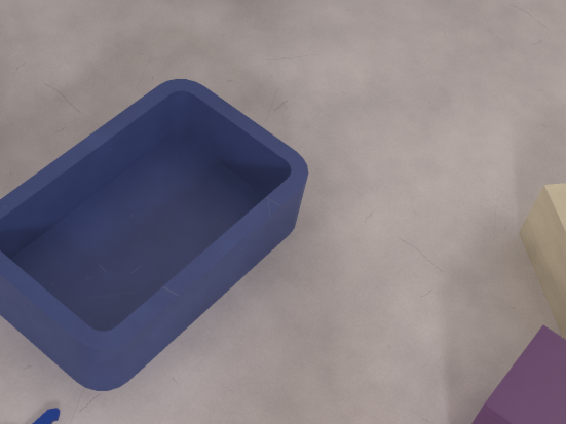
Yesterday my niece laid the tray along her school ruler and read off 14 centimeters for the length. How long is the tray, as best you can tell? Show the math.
Actual size = 14.0 cm (your figure)
There's nothing to calculate: the length is 14.0 cm.
